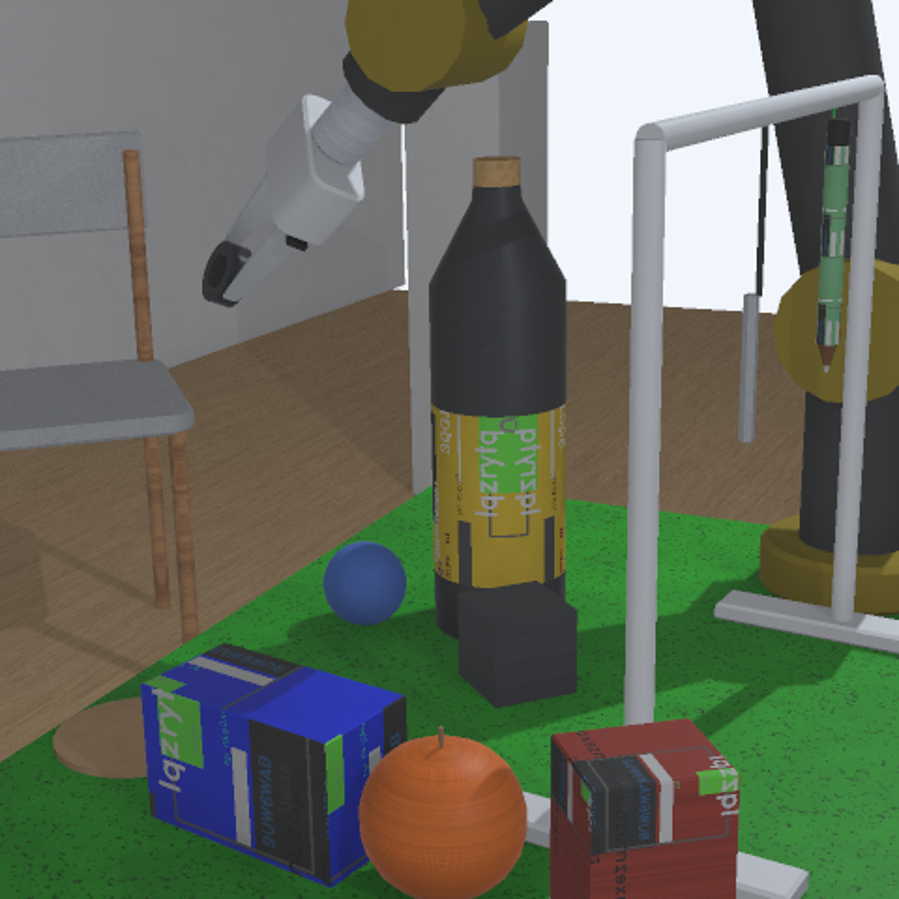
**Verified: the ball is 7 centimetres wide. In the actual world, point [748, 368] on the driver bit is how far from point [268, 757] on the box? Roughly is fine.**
42 centimetres

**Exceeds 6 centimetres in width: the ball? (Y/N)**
Y

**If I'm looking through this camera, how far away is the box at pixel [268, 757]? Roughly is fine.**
100 centimetres

